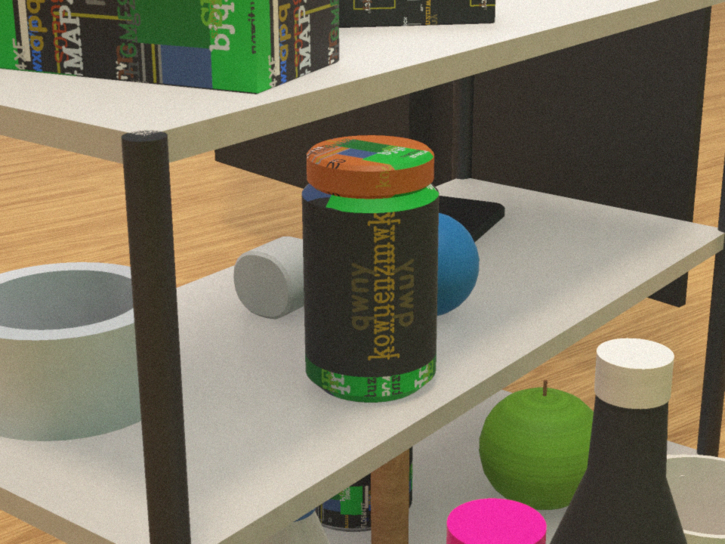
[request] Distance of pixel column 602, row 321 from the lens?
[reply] 71.3 cm
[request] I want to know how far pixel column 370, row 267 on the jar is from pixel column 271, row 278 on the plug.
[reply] 12.6 cm
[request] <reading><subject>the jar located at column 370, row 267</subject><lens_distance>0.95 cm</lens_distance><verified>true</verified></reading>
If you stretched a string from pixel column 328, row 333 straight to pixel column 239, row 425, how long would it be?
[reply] 5.8 cm
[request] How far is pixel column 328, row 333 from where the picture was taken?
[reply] 58.8 cm
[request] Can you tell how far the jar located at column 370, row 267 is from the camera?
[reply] That 0.95 cm doesn't fit this picture. I'd estimate 57 cm.
